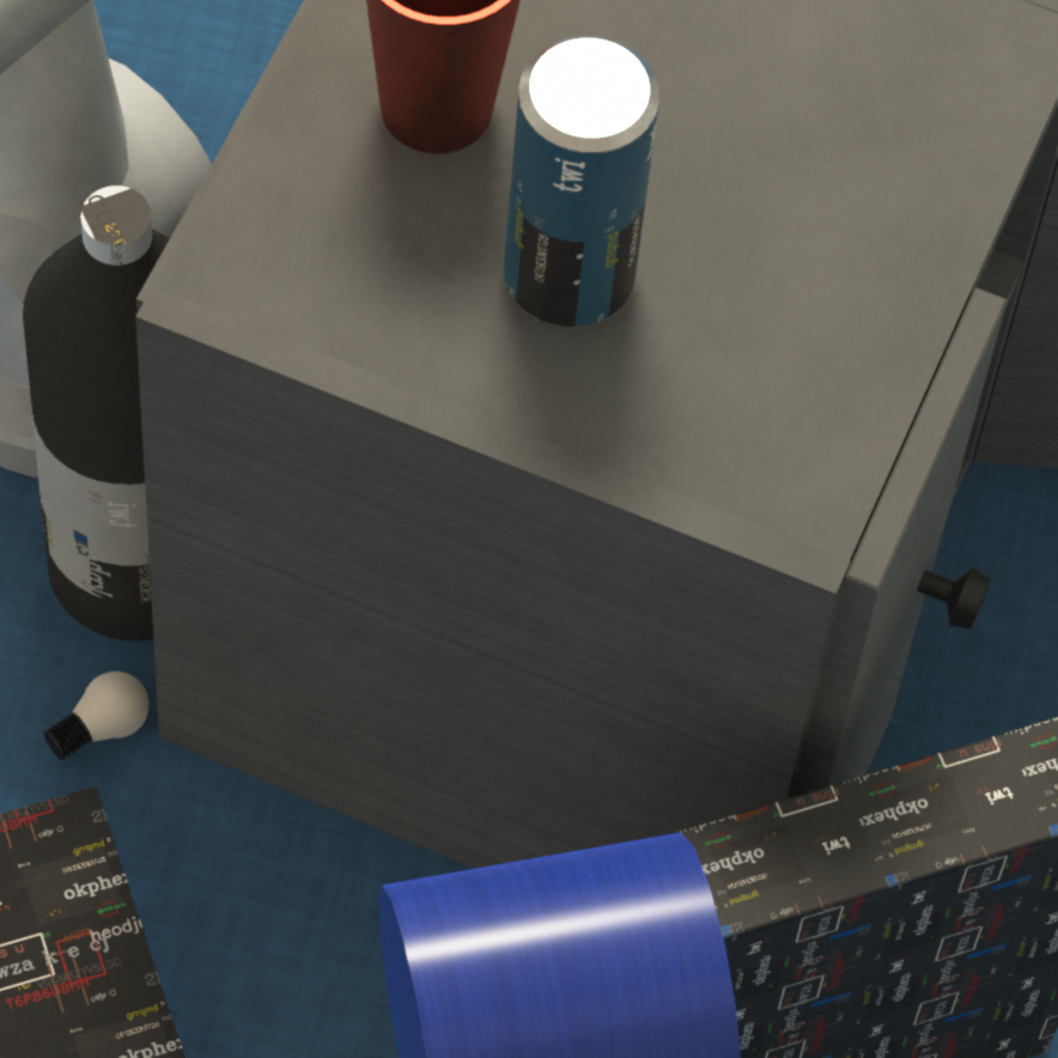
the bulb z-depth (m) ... 2.05
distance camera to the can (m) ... 1.64
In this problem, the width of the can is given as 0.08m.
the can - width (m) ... 0.08
